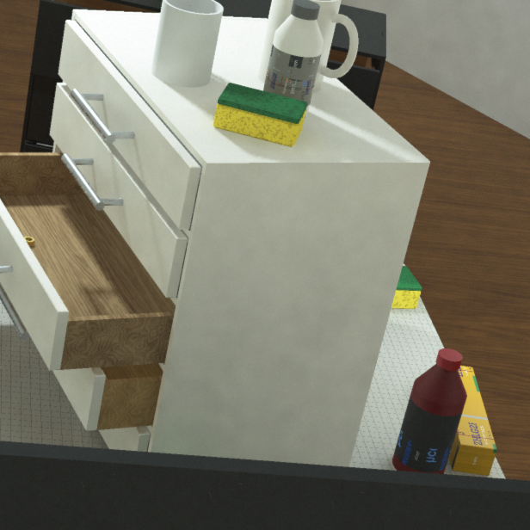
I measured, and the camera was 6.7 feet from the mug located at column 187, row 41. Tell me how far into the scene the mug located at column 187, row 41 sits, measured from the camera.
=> 6.7 feet
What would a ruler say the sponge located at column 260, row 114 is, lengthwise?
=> 0.4 feet
